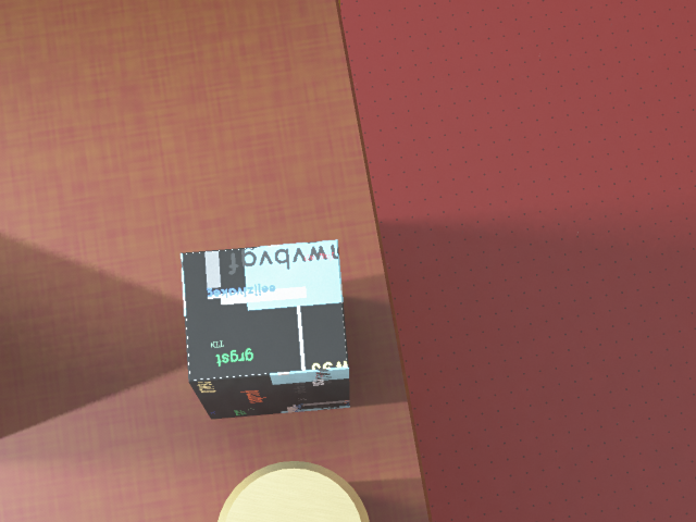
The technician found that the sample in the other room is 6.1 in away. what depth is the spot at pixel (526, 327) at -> It's 66 in away.
